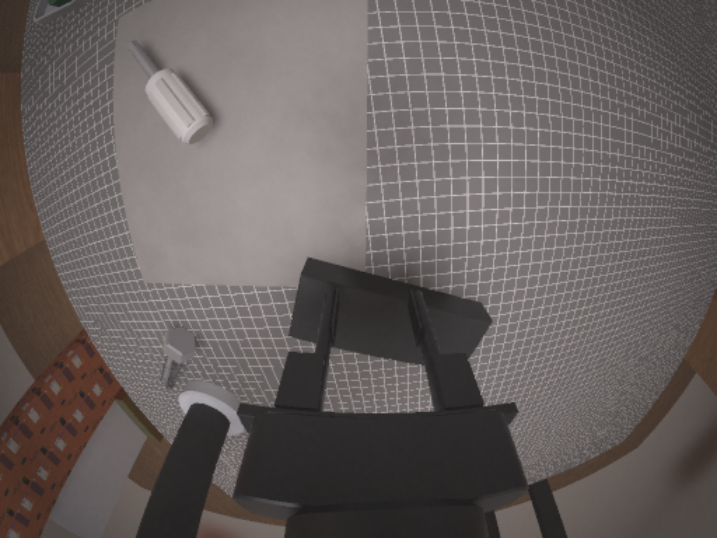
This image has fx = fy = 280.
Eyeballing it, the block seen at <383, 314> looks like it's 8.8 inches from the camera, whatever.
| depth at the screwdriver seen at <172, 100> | 5.1 inches |
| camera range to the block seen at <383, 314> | 7.5 inches |
